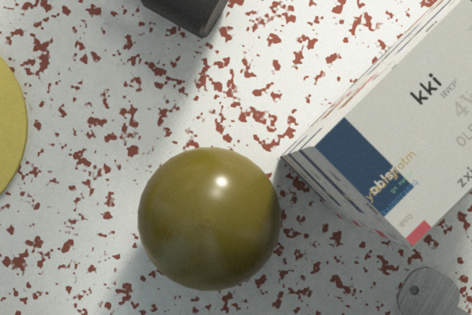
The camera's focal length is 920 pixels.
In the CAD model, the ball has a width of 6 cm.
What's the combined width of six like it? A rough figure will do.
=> 36 cm
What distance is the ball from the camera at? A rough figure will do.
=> around 36 cm
